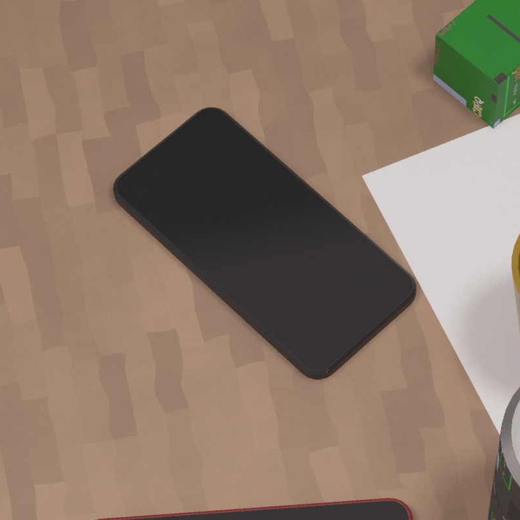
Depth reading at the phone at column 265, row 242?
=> 1075 millimetres
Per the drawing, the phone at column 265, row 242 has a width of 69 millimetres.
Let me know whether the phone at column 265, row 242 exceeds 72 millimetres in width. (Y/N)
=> N
